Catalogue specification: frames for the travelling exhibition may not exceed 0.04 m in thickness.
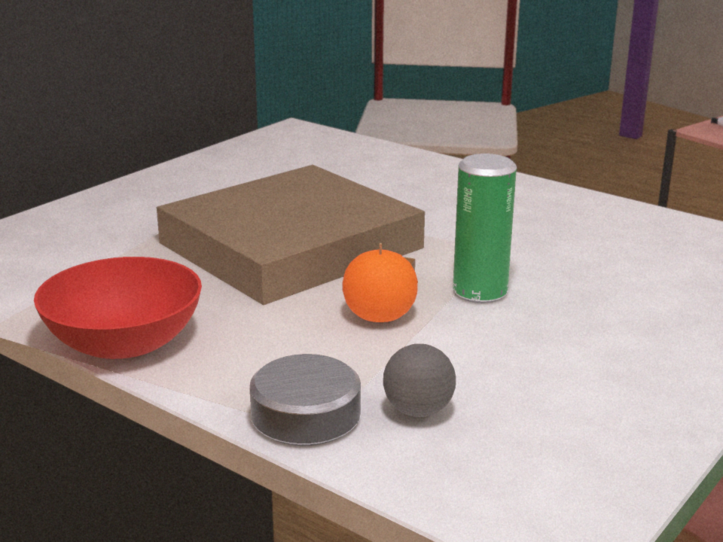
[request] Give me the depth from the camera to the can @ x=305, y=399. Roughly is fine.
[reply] 0.78 m.
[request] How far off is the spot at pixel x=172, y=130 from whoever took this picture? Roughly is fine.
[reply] 1.46 m.
